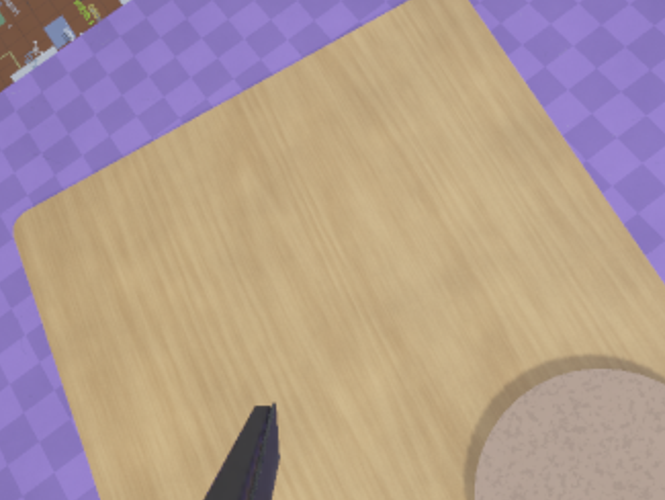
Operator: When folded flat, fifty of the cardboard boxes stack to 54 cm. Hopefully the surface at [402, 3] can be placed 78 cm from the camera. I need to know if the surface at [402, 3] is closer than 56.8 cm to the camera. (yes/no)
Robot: yes
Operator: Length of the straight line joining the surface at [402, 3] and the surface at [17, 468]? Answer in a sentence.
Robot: They're about 25.4 cm apart.
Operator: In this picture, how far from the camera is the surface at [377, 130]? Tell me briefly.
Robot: 41.1 cm, roughly.
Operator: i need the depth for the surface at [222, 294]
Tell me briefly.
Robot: Around 40.1 cm.
